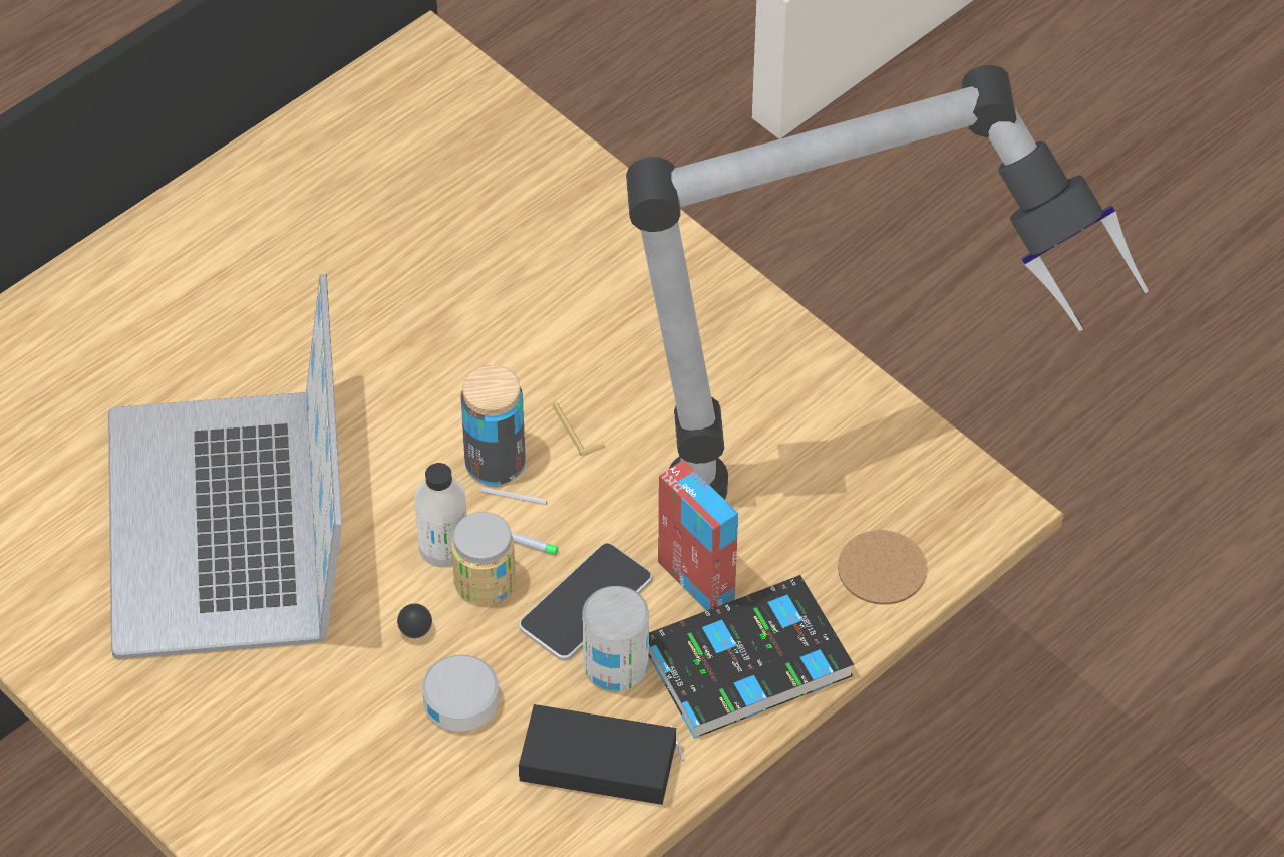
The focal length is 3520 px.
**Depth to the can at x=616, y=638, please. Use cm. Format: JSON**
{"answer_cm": 389}

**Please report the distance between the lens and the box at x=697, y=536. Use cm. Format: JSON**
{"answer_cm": 395}

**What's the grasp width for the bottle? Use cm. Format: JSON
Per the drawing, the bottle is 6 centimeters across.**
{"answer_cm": 6}

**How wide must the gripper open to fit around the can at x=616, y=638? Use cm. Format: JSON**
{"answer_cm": 8}

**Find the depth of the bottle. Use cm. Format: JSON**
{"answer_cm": 421}

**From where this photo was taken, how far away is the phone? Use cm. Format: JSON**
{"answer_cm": 425}

